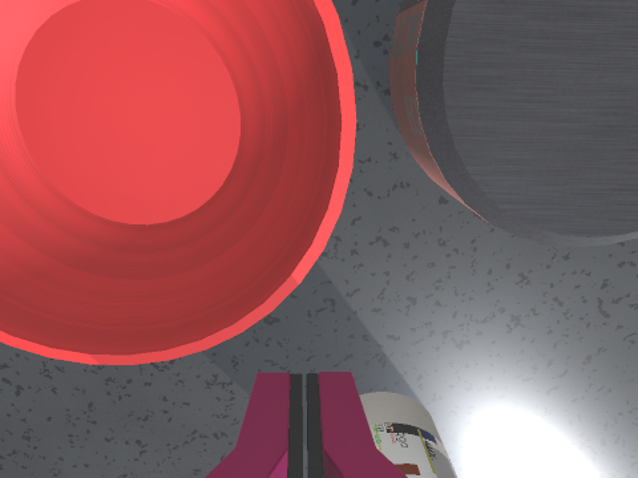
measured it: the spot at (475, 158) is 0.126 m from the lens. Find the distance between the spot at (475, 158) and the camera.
0.126 m
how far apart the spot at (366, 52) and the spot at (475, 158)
around 0.06 m
